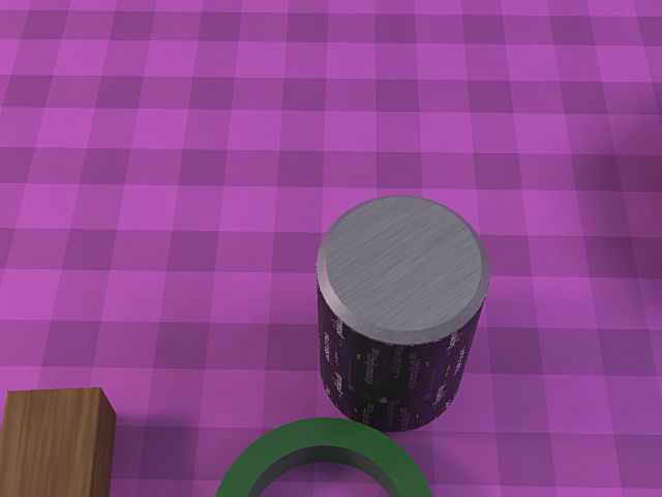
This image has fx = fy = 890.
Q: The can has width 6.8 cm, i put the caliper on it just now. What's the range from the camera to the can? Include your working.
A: Actual size = 6.8 cm, as given
Endpoints: (318, 313), (480, 313)
Apparent size = 480 - 318 = 162 px
Distance from the camera = focal length * actual size / apparent size = 890 * 6.8 / 162 = 37.4 cm
